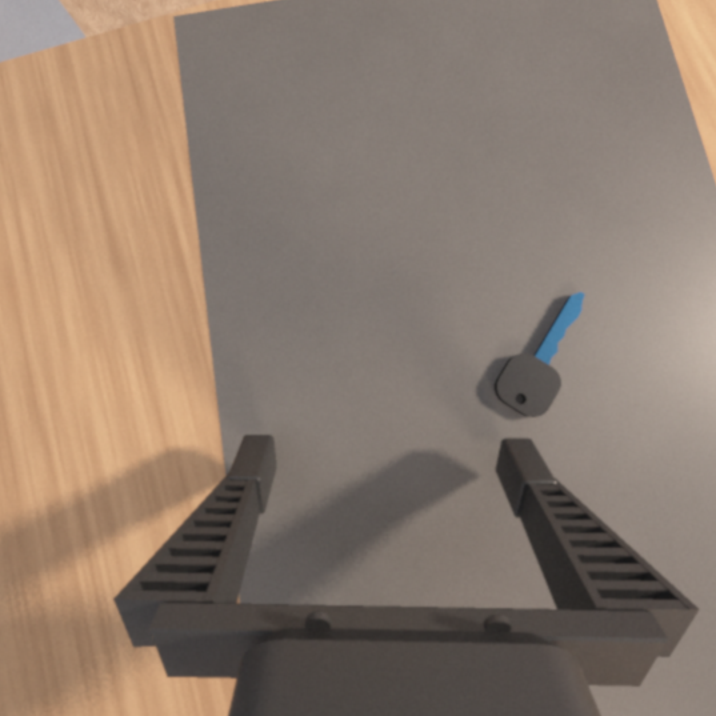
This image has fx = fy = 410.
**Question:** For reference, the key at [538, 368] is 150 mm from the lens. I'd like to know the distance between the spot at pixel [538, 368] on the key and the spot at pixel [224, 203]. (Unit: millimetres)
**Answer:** Straight line: 138 mm.

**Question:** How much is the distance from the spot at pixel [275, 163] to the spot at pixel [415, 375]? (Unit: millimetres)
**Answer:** Straight line: 104 mm.

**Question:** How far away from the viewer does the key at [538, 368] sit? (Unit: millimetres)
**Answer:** The depth is 150 mm.

